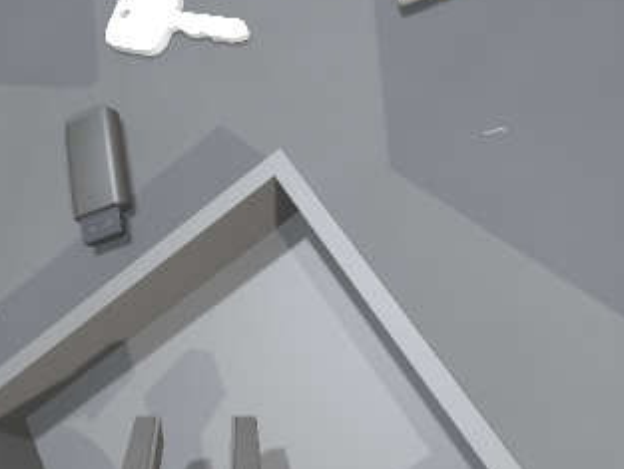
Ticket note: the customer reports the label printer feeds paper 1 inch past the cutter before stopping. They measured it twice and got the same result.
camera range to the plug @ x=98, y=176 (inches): 7
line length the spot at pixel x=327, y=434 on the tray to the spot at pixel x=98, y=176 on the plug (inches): 4
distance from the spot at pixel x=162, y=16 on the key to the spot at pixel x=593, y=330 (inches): 6
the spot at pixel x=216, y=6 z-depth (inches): 8
